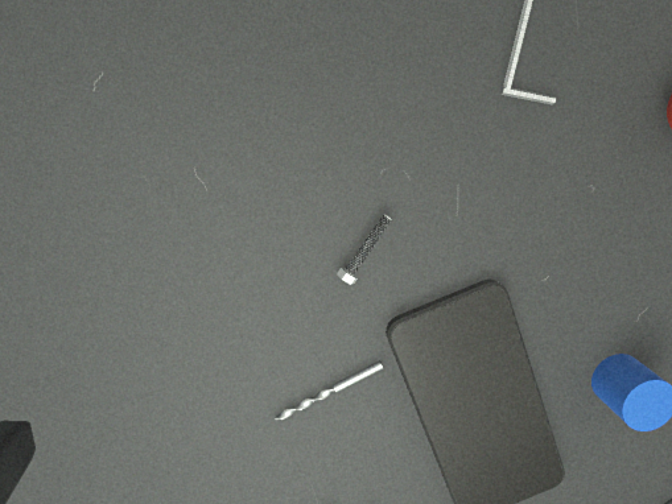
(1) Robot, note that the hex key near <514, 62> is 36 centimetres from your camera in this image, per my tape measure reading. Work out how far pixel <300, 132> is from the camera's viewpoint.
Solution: 36 centimetres
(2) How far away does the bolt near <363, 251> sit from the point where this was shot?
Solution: 38 centimetres
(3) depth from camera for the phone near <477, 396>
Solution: 42 centimetres
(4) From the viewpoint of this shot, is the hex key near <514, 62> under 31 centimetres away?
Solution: nope
